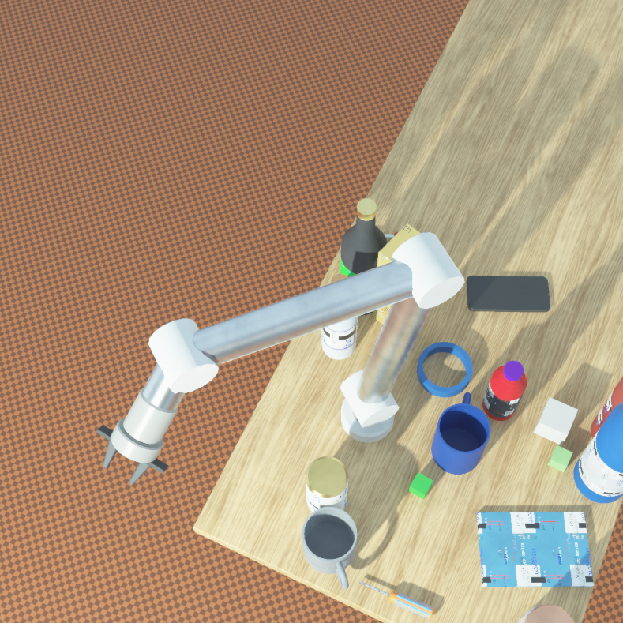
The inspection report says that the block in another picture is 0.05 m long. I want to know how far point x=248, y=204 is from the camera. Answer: 3.01 m
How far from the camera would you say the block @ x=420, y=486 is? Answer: 1.65 m
